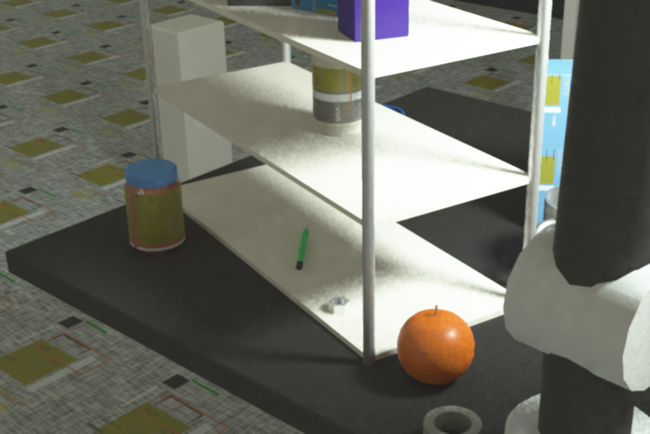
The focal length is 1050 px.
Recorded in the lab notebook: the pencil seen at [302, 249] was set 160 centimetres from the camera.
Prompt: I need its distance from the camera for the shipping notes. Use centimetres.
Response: 160 centimetres

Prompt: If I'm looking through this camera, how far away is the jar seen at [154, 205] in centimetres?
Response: About 159.8 centimetres

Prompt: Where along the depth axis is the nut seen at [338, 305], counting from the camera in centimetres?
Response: About 143.5 centimetres

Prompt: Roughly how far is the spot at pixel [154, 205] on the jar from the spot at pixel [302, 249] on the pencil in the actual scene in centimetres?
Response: About 23.4 centimetres

